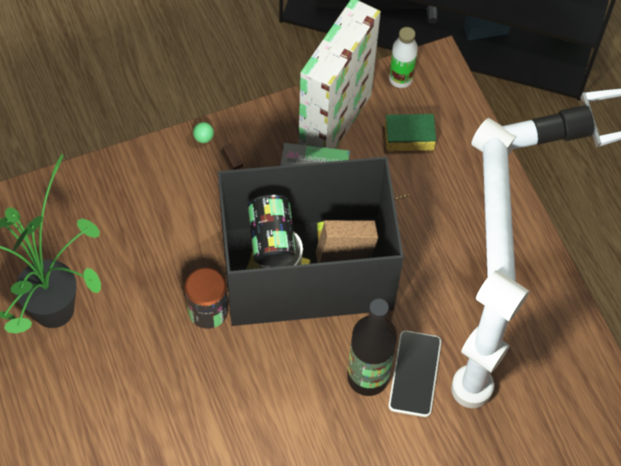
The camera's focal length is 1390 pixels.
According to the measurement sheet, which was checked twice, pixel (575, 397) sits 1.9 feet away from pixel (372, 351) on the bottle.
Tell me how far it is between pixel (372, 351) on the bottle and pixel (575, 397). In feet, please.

1.9 feet

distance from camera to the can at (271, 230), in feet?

10.7 feet

